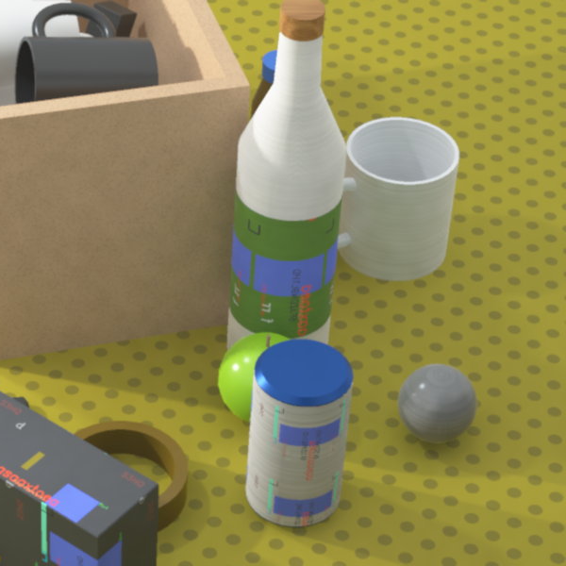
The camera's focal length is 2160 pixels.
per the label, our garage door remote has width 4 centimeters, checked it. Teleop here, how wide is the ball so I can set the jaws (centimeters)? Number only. 6
